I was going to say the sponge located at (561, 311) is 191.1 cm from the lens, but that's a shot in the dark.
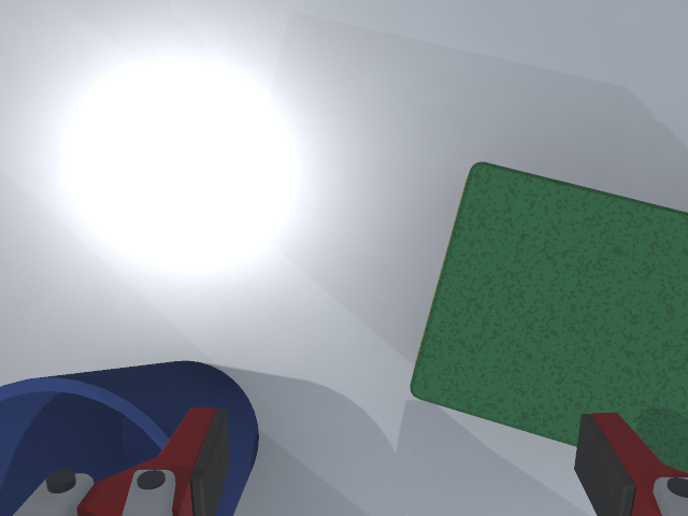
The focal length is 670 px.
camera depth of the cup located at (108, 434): 21.4 cm
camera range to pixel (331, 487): 21.5 cm
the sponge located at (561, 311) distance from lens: 16.8 cm
